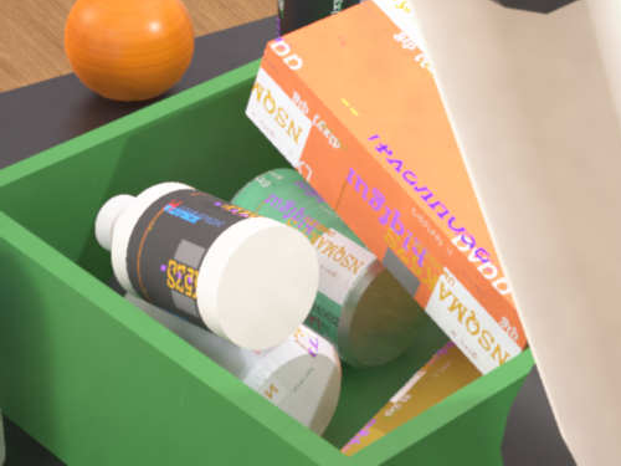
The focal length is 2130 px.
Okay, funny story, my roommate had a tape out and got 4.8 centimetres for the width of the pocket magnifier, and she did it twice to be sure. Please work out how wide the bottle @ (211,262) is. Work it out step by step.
Depth ~ 101.7 cm
Endpoints: (181, 318), (227, 203)
Span in pixels = sqrt((227 - 181)**2 + (318 - 203)**2) = 124 px
True span = depth * span in pixels / focal length = 101.7 * 124 / 2130 = 5.9 cm
